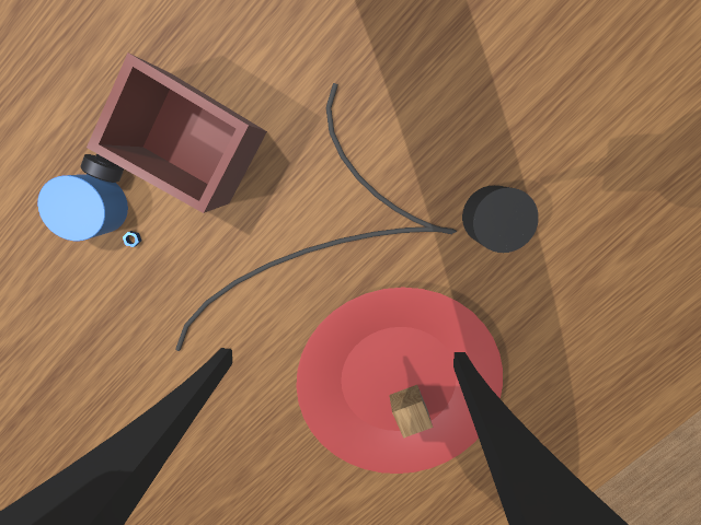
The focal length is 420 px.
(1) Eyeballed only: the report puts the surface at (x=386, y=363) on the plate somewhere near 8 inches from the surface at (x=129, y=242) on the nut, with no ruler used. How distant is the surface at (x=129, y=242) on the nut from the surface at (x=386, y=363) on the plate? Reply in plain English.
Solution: Approximately 10.7 inches.
